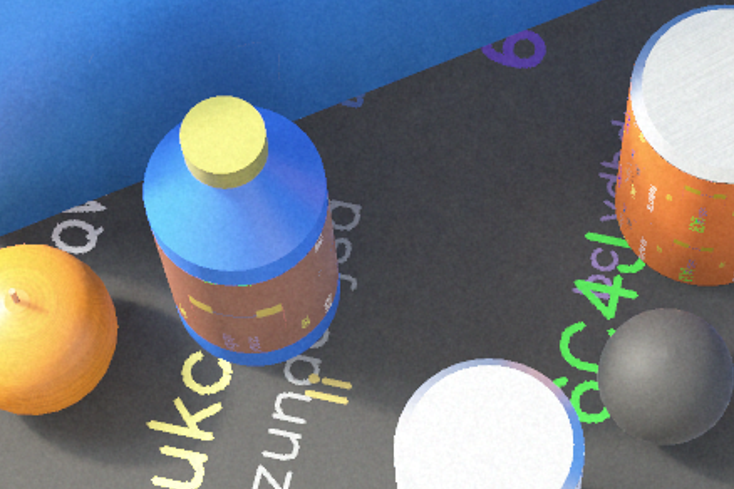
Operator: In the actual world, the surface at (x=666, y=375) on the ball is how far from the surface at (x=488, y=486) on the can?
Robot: My estimate is 0.117 metres.
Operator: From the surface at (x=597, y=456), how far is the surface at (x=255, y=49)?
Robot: That's roughly 0.209 metres.
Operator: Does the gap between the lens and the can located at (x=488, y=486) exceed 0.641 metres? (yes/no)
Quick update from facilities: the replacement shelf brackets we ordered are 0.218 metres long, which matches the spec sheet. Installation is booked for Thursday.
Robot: yes
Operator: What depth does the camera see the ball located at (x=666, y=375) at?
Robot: Depth: 0.891 metres.
